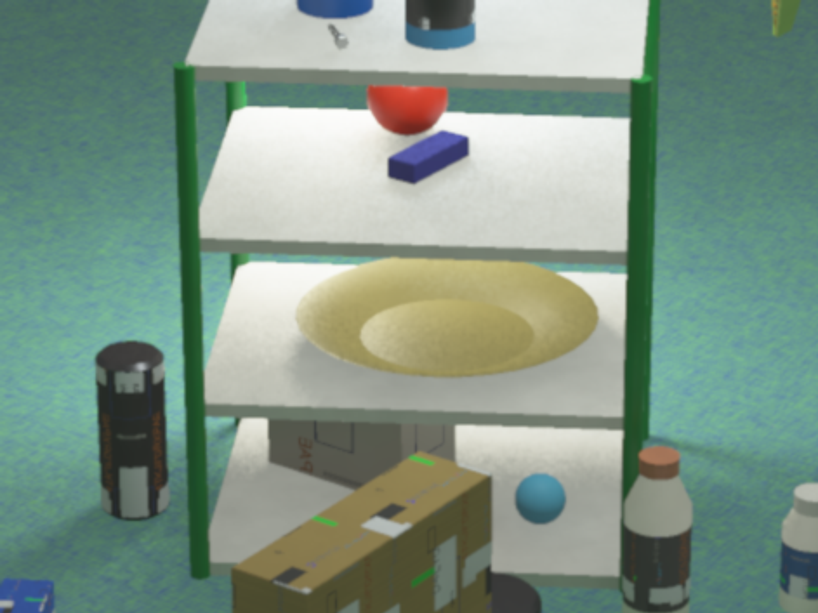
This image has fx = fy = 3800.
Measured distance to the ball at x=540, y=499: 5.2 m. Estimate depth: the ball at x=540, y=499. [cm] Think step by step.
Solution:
Depth: about 520.0 cm (your figure)
No estimate is needed, so the answer is 520.0 cm.
